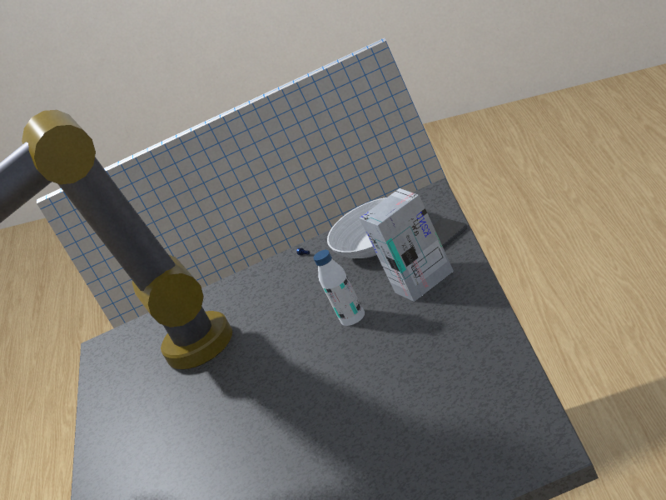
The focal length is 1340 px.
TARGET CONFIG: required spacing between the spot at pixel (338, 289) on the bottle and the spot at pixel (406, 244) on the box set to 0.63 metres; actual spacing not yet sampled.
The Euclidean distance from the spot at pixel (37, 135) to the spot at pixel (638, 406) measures 1.72 metres.
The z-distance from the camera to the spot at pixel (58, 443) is 4.28 metres.
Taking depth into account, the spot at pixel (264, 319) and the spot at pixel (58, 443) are 1.97 metres apart.
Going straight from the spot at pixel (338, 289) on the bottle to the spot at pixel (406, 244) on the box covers 0.14 metres.
